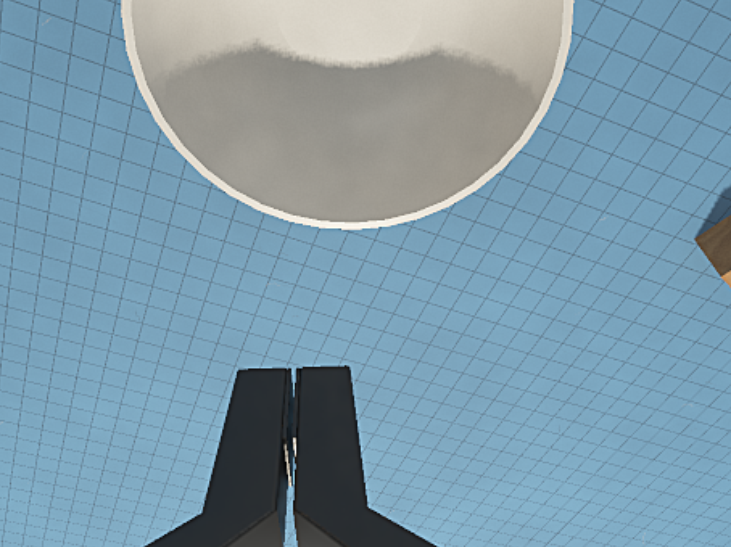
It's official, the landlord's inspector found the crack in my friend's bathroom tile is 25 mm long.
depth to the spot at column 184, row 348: 359 mm
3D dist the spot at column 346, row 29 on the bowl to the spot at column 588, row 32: 94 mm
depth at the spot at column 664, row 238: 318 mm
